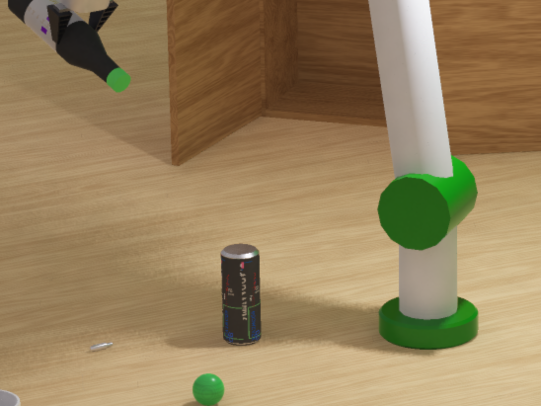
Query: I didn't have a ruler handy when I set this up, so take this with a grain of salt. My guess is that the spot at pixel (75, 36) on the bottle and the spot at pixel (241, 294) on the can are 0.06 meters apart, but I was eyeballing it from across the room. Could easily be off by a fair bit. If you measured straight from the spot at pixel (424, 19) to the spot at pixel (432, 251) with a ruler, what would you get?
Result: 0.32 meters.
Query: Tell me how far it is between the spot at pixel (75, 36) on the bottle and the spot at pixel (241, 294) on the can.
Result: 0.44 meters.
